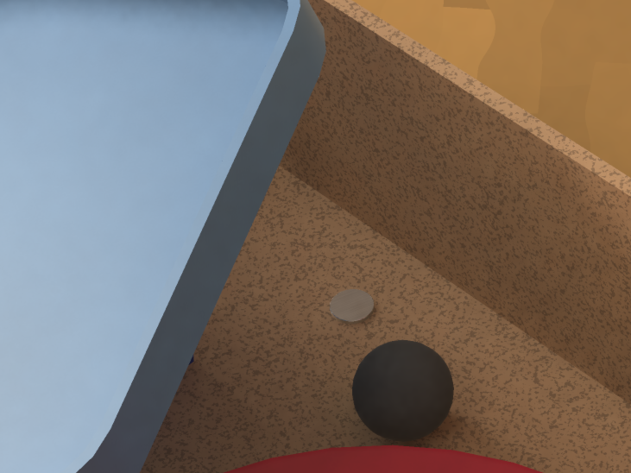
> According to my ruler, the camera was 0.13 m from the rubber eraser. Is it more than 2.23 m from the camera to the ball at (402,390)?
no
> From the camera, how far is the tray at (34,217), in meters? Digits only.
1.43
